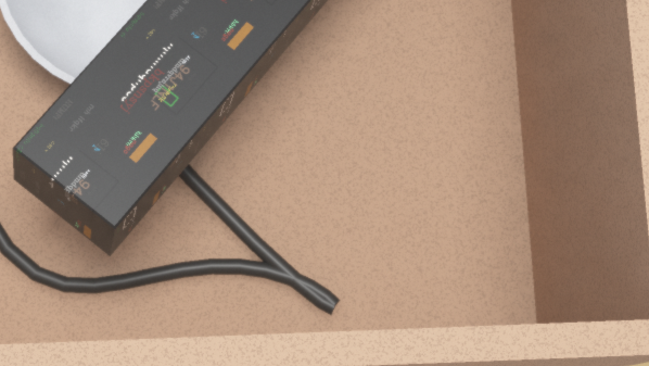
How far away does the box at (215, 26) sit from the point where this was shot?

approx. 22.2 inches

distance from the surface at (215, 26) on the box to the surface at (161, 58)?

approx. 1 inch

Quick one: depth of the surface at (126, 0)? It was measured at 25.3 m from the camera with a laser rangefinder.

That 25.3 m doesn't fit this picture. I'd estimate 25.3 inches.

